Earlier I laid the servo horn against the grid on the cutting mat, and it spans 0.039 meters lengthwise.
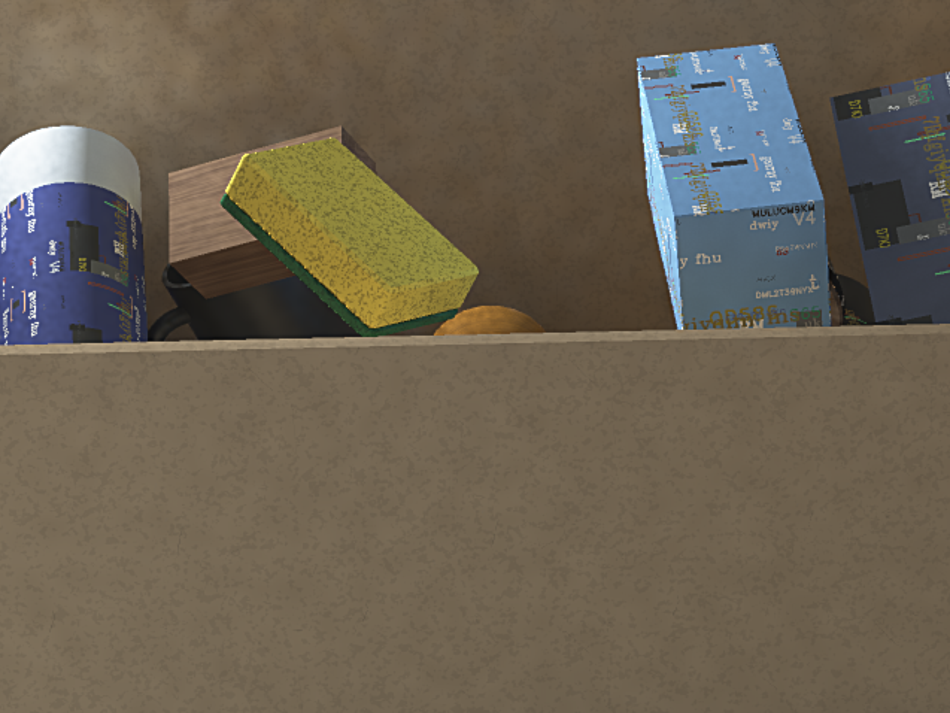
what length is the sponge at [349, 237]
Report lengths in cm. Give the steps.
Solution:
Depth: about 214.6 cm
Opposite edges: (255, 152), (440, 320)
Apparent size = sqrt((440 - 255)^2 + (320 - 152)^2) = 250 px
Focal length: about 4440 px
Physical size = depth * apparent size / focal length = 214.6 * 250 / 4440 = 12.1 cm
